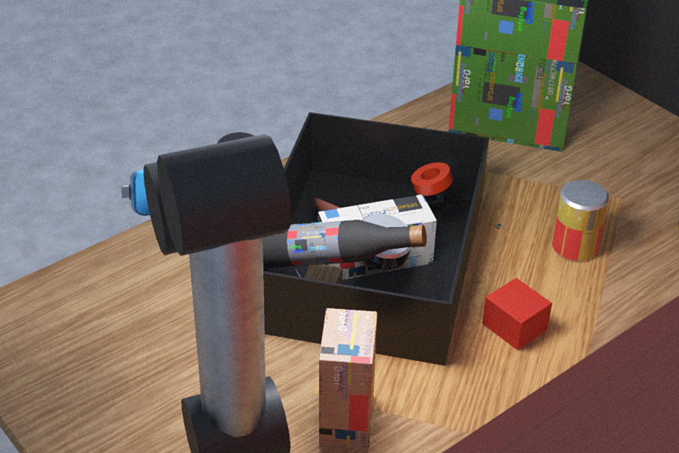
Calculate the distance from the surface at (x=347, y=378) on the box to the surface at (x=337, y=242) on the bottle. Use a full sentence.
As the crow flies, the surface at (x=347, y=378) on the box to the surface at (x=337, y=242) on the bottle is 23.6 centimetres.

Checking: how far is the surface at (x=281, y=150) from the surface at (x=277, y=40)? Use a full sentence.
From the surface at (x=281, y=150) to the surface at (x=277, y=40) it is 61.5 centimetres.

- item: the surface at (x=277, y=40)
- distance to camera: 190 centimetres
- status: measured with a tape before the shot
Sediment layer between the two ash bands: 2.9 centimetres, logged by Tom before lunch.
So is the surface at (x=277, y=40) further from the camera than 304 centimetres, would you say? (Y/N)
N

